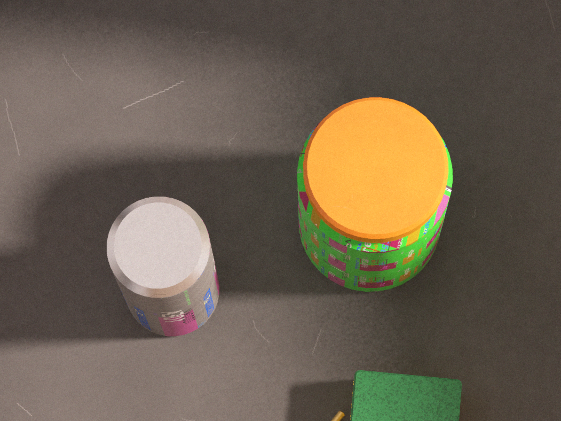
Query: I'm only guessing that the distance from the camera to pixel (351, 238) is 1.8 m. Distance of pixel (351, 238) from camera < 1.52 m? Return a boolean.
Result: true
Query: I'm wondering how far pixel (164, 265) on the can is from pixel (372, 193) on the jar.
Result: 0.11 m
